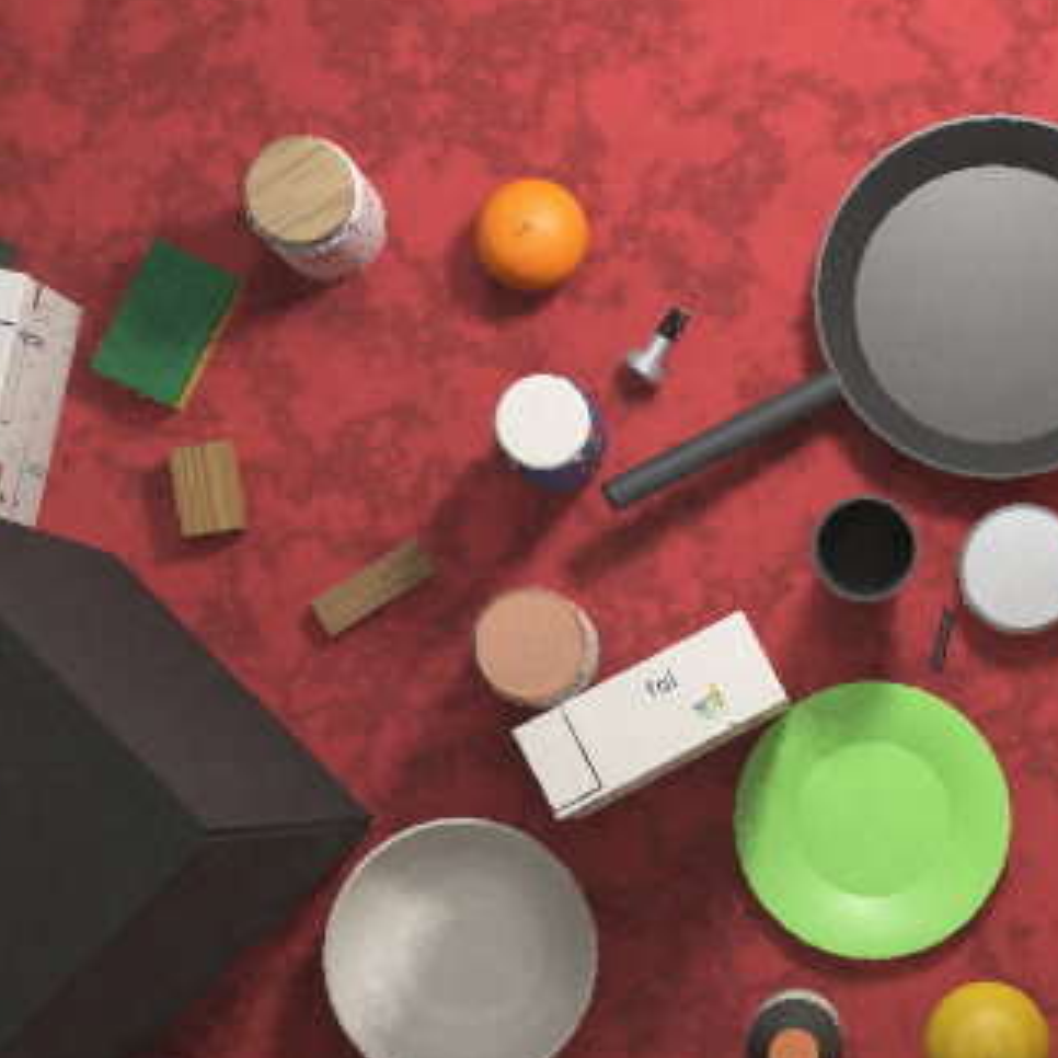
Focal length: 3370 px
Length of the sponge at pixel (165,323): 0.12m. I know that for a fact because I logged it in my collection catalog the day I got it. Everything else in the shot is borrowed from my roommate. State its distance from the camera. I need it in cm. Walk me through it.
Real span ≈ 12.0 cm (given)
Endpoints: (135, 390), (199, 261)
Span in pixels = √((199 − 135)² + (390 − 261)²) = 144 px
Depth = focal length × real span / span in pixels = 3370 × 12.0 / 144 = 280.8 cm
